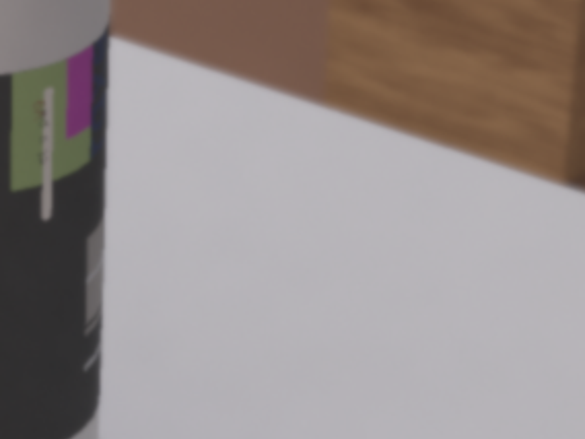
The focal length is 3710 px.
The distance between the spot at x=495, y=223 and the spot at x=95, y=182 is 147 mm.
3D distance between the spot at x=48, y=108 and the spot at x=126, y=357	102 mm
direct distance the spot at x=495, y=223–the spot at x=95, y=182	147 mm
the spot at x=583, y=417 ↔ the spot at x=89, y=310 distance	105 mm
